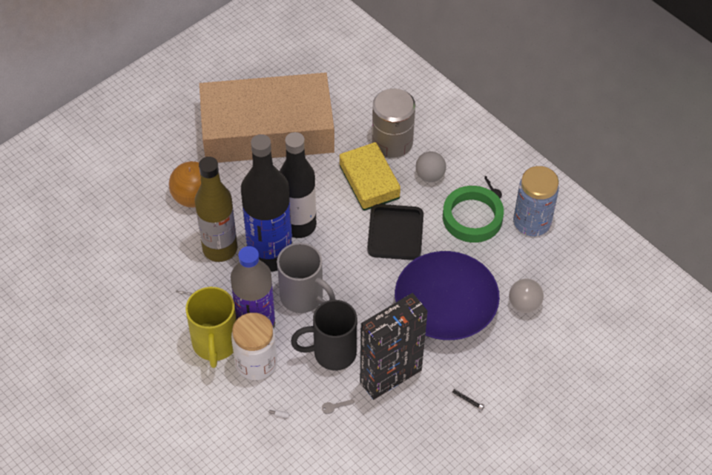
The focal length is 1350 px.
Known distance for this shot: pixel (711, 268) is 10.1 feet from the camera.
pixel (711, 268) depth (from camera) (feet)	10.1
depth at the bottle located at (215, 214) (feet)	7.1
